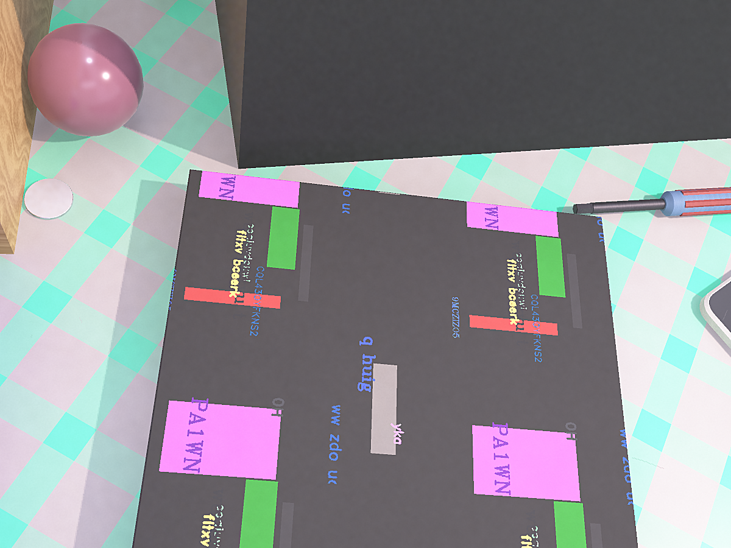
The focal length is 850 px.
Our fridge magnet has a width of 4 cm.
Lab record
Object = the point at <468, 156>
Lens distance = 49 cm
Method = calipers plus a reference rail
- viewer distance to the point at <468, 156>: 49 cm
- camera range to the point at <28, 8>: 43.2 cm
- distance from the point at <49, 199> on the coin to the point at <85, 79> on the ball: 6.5 cm
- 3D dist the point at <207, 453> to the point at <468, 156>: 23 cm
